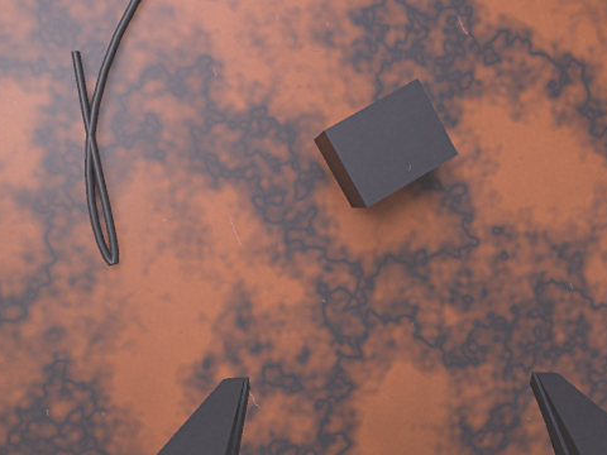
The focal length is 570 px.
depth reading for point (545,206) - 332 mm
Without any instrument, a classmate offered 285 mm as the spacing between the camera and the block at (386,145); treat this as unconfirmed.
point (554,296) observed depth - 334 mm
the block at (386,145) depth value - 280 mm
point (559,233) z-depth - 333 mm
